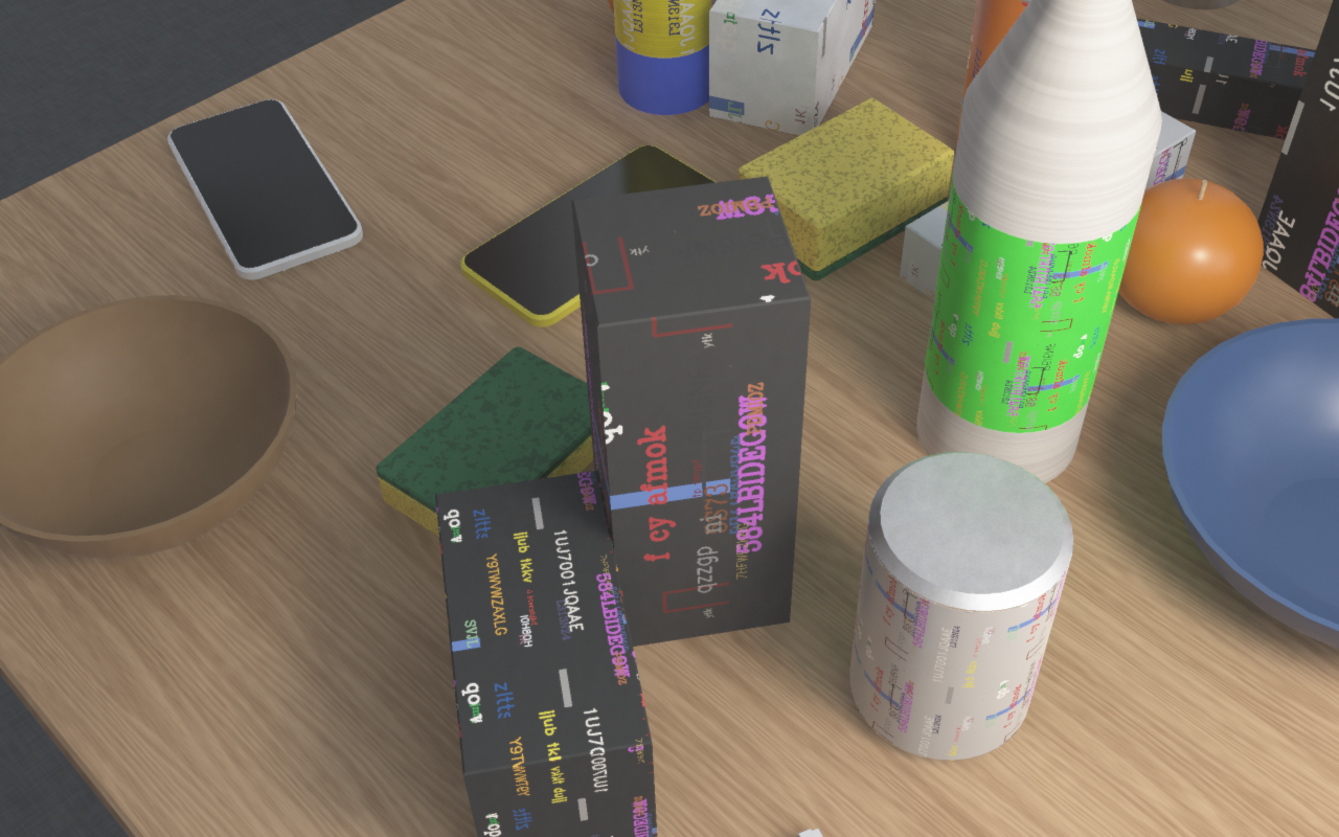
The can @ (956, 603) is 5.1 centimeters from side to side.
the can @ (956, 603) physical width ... 5.1 centimeters.
